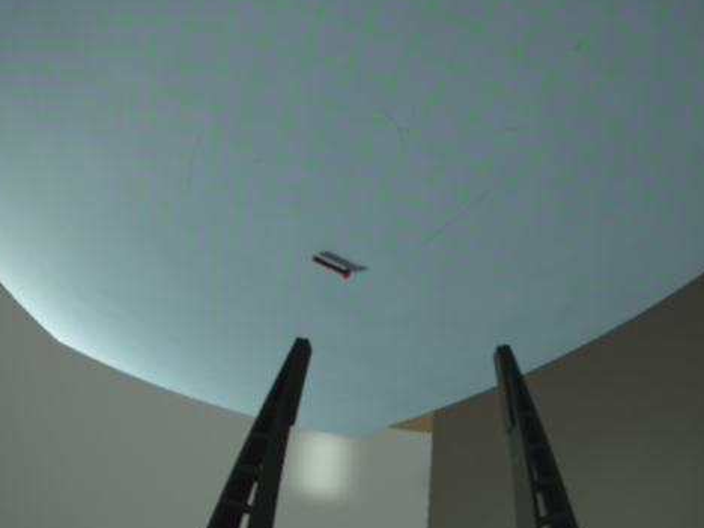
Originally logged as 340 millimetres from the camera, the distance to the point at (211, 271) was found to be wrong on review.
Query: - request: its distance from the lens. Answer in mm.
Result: Roughly 249 millimetres
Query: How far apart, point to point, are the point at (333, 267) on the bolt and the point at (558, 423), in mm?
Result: Roughly 576 millimetres
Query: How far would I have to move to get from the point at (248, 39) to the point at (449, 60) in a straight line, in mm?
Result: Roughly 77 millimetres
